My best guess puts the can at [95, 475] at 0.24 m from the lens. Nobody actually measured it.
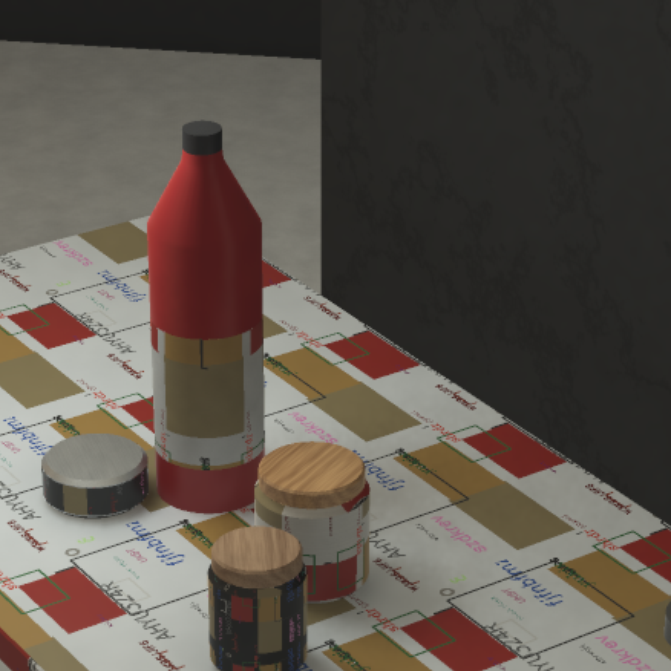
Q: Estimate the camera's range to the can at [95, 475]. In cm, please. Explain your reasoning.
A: True size ≈ 8.4 cm
Endpoints: (42, 476), (147, 476)
Size in pixels = 147 - 42 = 105 px
Focal length ≈ 2680 px
Distance = focal length * true size / size in pixels = 2680 * 8.4 / 105 = 214.4 cm
